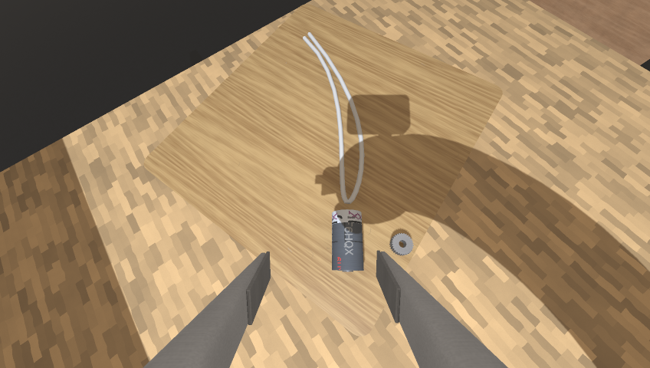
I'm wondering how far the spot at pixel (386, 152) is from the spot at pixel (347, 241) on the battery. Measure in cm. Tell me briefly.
Around 13.3 cm, point to point.
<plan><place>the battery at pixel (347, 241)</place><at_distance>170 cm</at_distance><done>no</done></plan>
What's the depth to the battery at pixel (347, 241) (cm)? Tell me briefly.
23.8 cm.
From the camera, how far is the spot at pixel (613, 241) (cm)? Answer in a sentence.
I'd estimate 25.8 cm.
